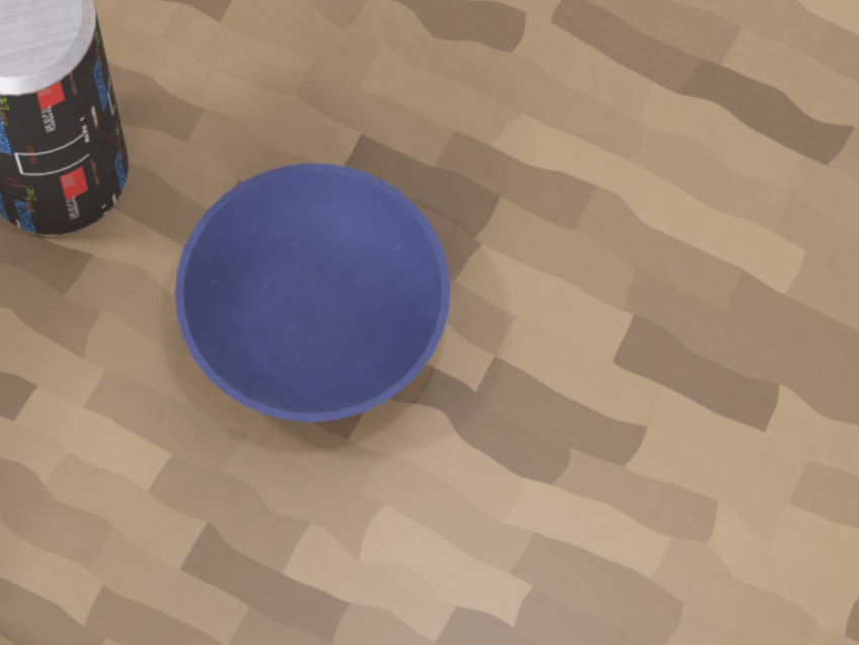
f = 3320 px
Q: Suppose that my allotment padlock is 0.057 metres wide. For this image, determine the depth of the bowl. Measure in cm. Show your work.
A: Actual span ≈ 9.5 cm
Edge pixels: (175, 292), (449, 292)
Span in the image = 449 - 175 = 274 px
Depth = focal length × actual span / span in the image = 3320 × 9.5 / 274 = 115.1 cm
